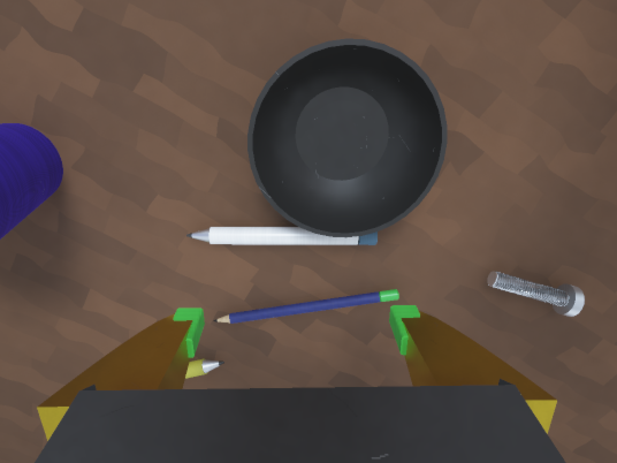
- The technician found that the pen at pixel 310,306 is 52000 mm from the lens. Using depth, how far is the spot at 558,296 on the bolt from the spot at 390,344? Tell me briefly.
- Approximately 127 mm.
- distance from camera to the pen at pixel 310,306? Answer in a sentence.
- About 323 mm, going by the photo. Is 52000 mm a typo?
